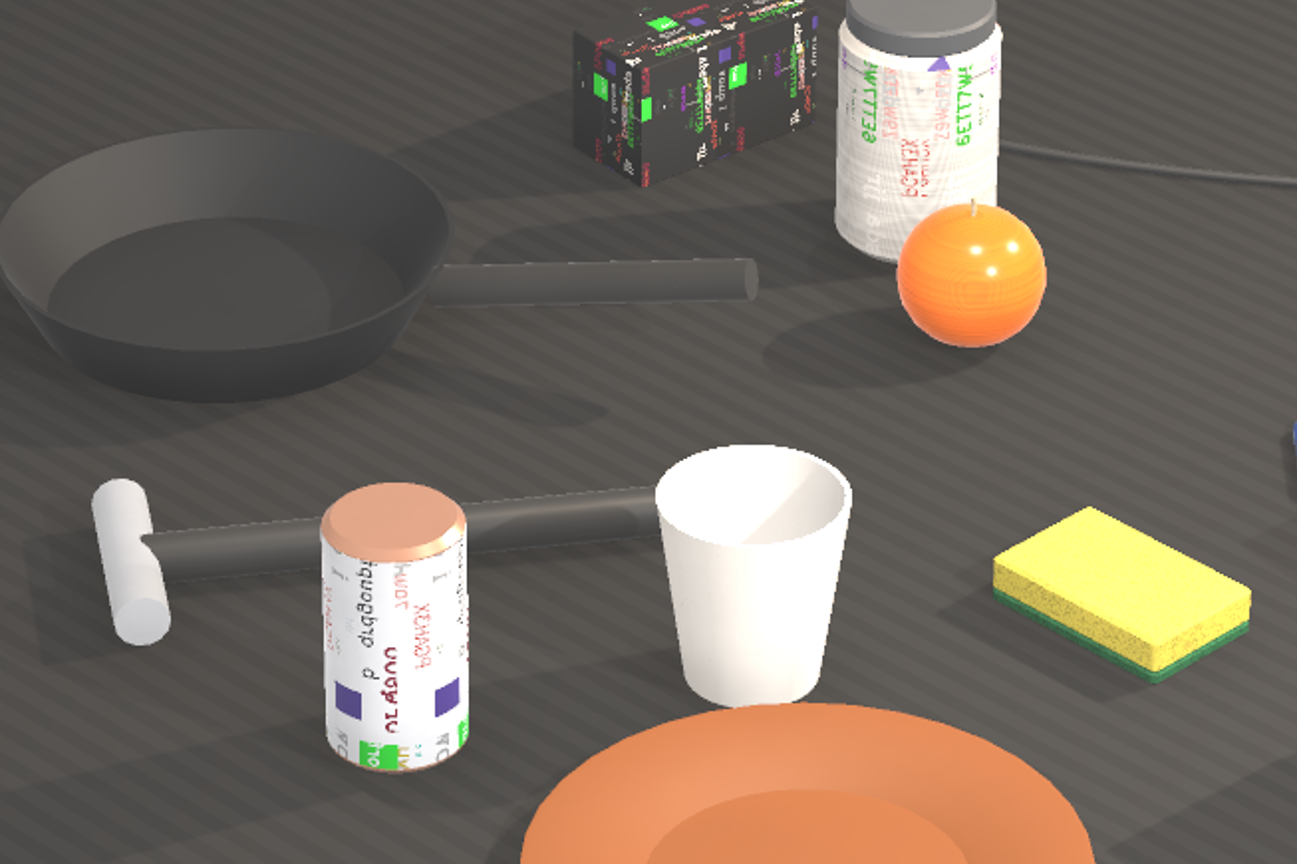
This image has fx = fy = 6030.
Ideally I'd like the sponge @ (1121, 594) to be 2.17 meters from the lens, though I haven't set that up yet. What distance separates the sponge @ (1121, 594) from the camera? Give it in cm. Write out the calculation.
Physical size ~ 11.0 cm
Edge pixels: (1026, 543), (1220, 647)
Size in the image = sqrt((1220 - 1026)**2 + (647 - 543)**2) = 220 px
Depth = focal length * physical size / size in the image = 6030 * 11.0 / 220 = 301.5 cm
